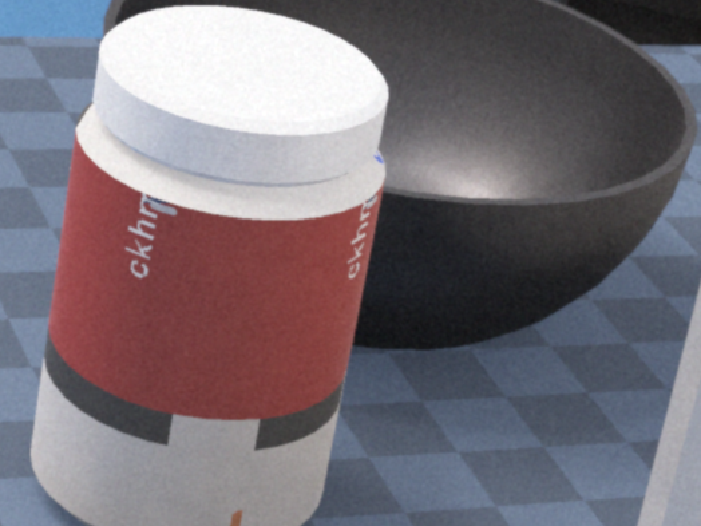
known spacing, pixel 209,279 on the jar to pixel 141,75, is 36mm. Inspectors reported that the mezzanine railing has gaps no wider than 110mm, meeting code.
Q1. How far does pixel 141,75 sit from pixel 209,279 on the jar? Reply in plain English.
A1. The vector from pixel 209,279 on the jar to pixel 141,75 has a length of 36mm.

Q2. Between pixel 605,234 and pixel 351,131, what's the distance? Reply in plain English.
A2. Measured point to point, pixel 605,234 and pixel 351,131 are 95mm apart.

